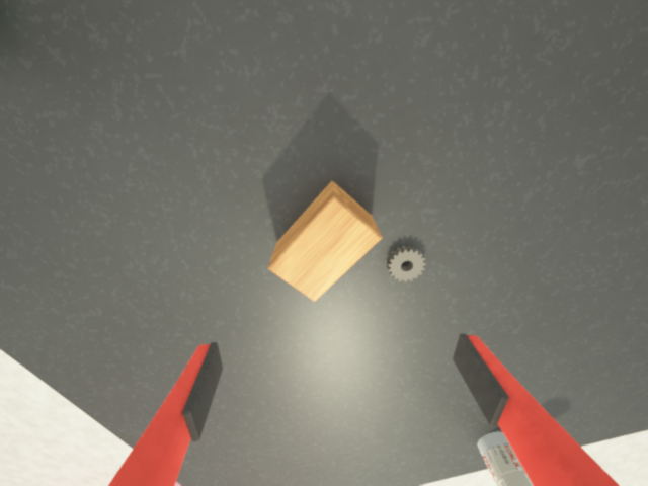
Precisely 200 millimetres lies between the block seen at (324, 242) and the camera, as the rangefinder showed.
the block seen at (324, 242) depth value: 200 millimetres.
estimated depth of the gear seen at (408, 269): 258 millimetres.
